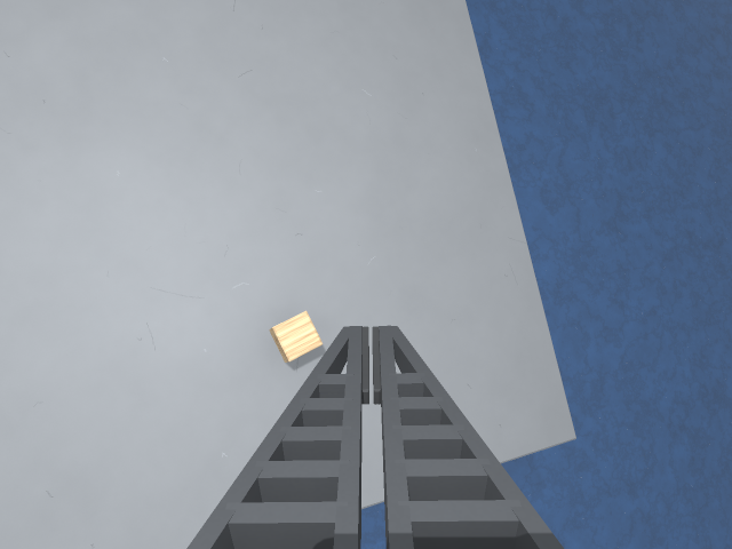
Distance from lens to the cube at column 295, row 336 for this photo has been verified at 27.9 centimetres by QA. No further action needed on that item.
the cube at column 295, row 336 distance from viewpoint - 27.9 centimetres
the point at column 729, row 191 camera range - 127.1 centimetres
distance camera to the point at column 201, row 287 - 29.1 centimetres
